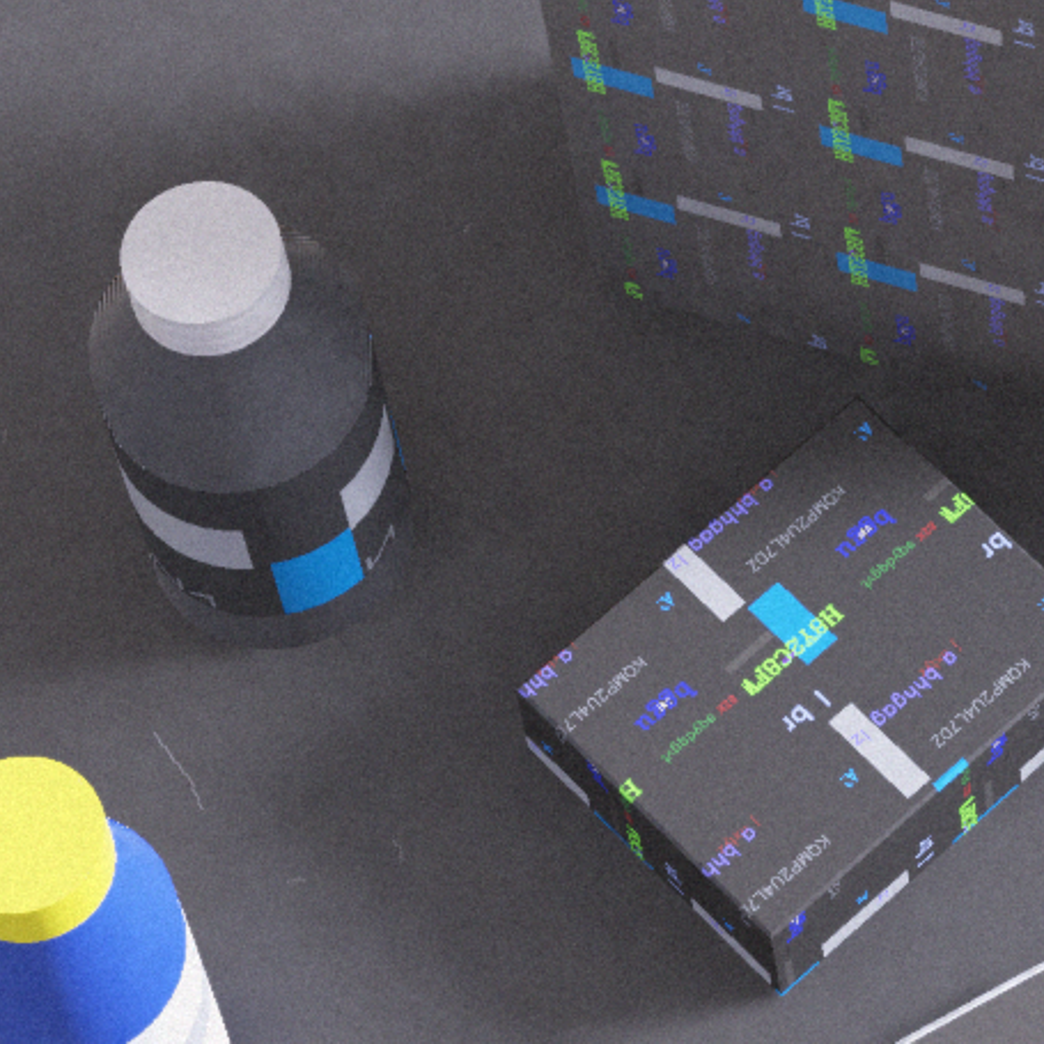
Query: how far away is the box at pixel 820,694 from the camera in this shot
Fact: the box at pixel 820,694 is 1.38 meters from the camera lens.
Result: The depth of the box at pixel 820,694 is 1.38 meters.
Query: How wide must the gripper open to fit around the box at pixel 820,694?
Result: The width across the box at pixel 820,694 works out to 0.09 meters.
